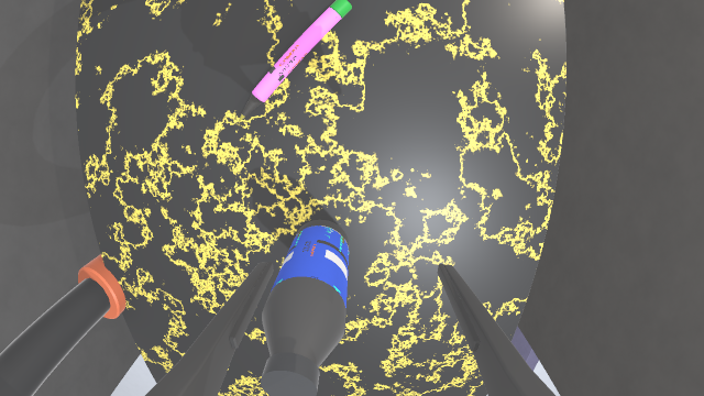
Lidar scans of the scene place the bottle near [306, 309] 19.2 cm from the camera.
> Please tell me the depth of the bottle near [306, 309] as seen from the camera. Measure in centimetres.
19.2 cm
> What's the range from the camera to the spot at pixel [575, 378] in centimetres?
about 50.2 cm
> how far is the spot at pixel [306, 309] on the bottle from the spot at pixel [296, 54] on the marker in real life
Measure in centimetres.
about 22.9 cm
